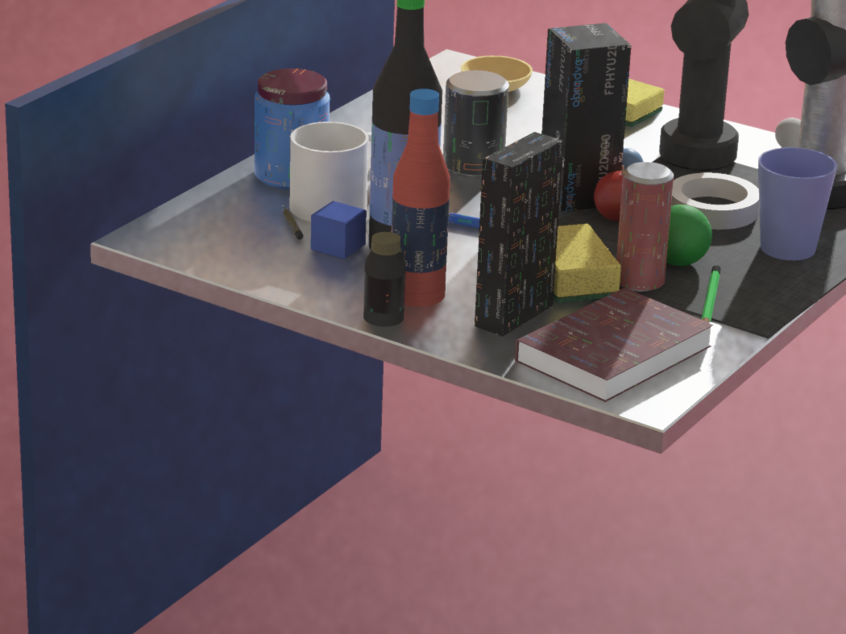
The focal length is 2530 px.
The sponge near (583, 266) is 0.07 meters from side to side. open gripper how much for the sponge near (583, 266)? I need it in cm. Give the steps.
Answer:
True span: about 7.0 cm, as given
No estimate is needed, so the answer is 7.0 cm.
